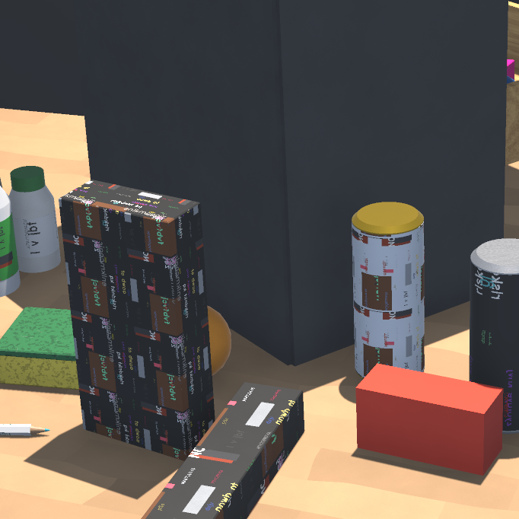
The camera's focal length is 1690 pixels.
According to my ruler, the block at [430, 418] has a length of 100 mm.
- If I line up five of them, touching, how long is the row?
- 500 mm.
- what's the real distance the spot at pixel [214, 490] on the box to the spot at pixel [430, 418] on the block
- About 163 mm.
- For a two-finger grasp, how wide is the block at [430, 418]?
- About 60 mm.
